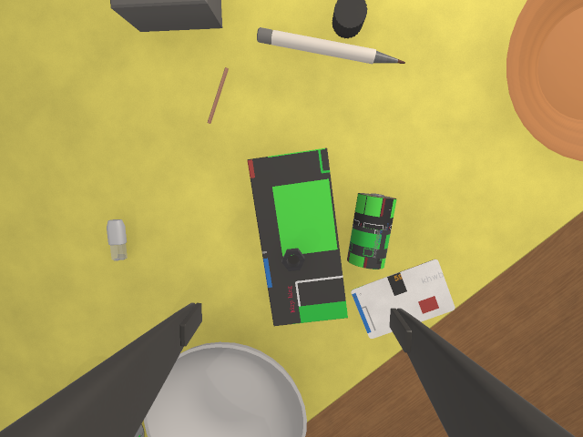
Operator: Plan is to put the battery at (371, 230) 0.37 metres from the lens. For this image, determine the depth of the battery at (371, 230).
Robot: 0.273 metres
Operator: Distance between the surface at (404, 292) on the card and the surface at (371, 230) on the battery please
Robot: 0.083 metres
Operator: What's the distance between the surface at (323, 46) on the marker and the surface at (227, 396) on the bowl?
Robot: 0.341 metres
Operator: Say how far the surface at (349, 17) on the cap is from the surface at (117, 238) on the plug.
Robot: 0.276 metres
